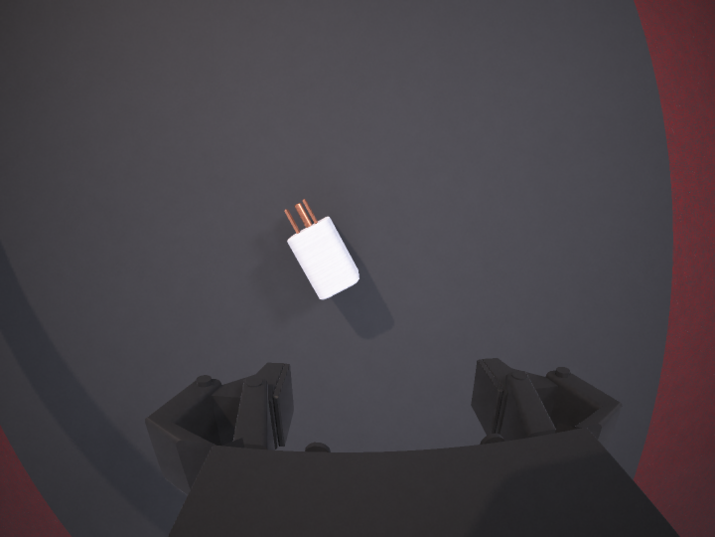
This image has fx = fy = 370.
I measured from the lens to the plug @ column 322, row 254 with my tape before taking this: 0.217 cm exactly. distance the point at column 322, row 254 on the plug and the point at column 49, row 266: 0.255 metres
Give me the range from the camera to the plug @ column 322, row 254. 0.217 cm can't be right. It looks like about 0.217 metres.
